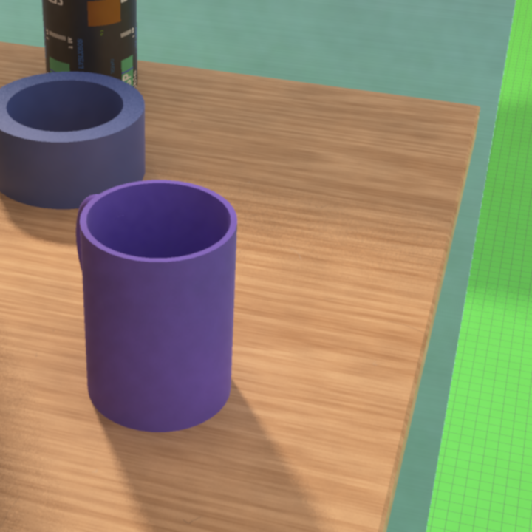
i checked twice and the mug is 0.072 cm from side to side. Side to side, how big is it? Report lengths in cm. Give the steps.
0.072 cm can't be right, so I'll go by the picture.
Distance from the camera ≈ 57.3 cm
Edge pixels: (83, 306), (233, 306)
Size in pixels = 233 - 83 = 150 px
Focal length ≈ 1200 px
Real size = distance from the camera * size in pixels / focal length = 57.3 * 150 / 1200 = 7.2 cm
